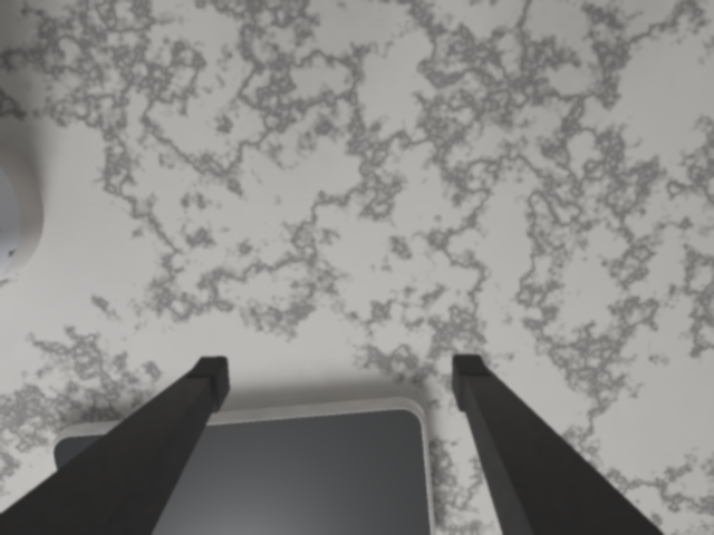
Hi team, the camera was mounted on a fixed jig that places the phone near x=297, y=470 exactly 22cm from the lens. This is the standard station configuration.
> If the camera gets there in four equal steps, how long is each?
That would be 5.5cm.
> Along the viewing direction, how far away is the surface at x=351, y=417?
Depth: 21.4cm.
